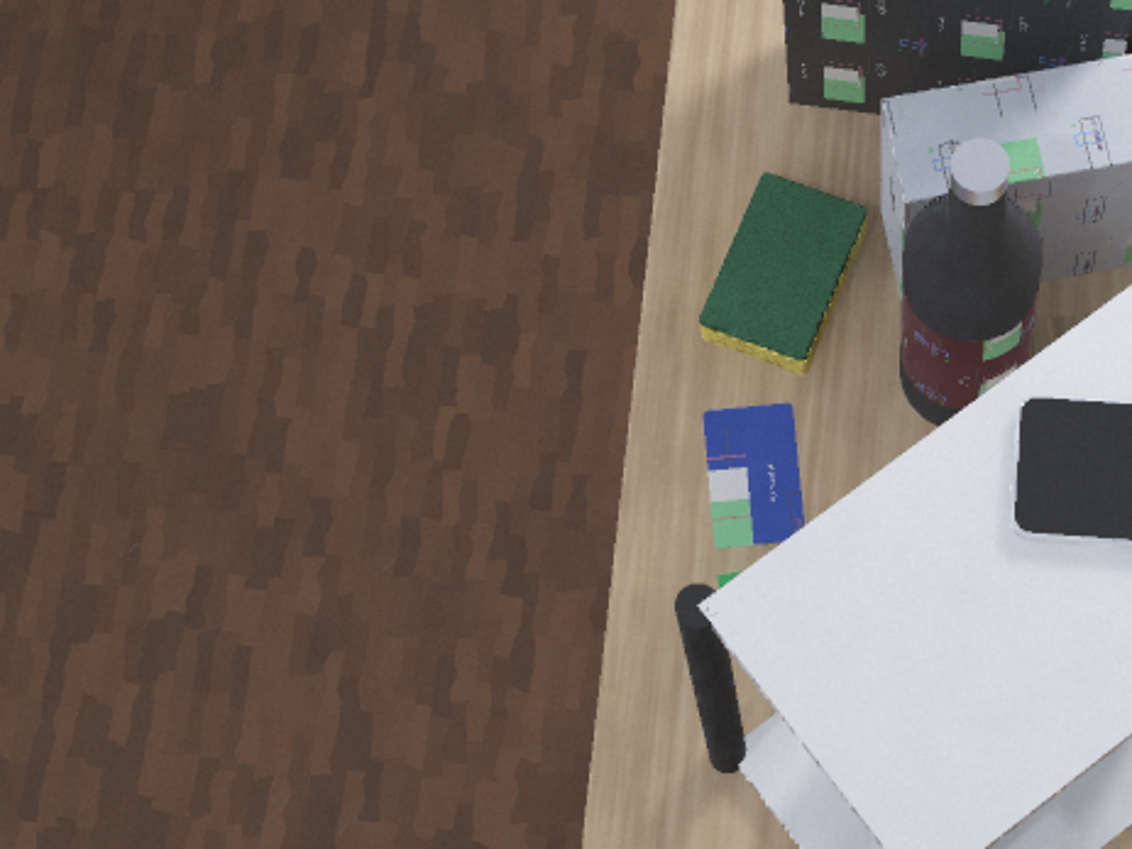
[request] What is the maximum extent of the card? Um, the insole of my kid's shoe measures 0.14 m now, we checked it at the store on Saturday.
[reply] About 0.08 m
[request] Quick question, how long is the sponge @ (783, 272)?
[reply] About 0.11 m
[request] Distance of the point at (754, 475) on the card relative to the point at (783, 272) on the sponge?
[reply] About 0.12 m
